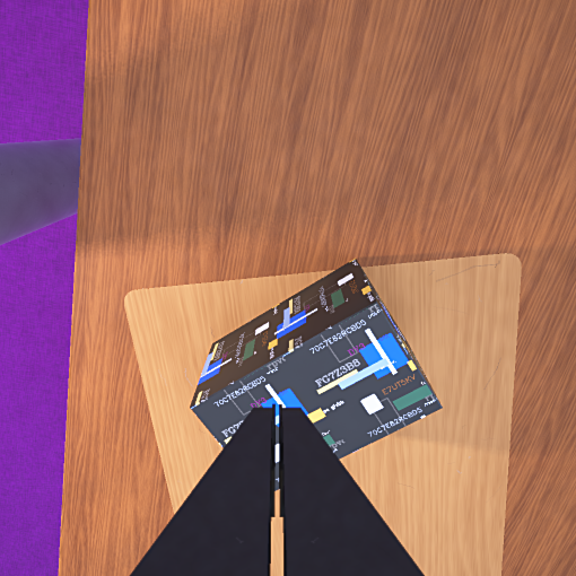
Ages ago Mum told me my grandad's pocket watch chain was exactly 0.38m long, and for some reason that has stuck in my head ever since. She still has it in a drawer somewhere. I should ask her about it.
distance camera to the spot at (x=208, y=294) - 0.309m.
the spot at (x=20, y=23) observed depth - 1.049m.
